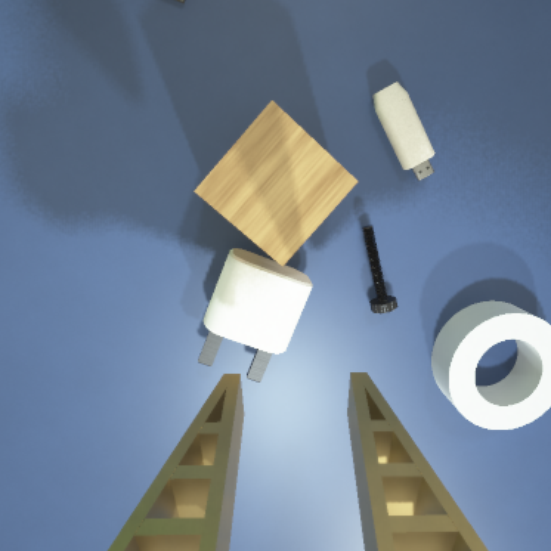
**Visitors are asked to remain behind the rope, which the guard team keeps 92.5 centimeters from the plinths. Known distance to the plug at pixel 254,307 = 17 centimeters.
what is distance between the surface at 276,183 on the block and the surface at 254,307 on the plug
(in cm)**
5 cm

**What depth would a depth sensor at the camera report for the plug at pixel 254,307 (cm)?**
It's 17 cm.

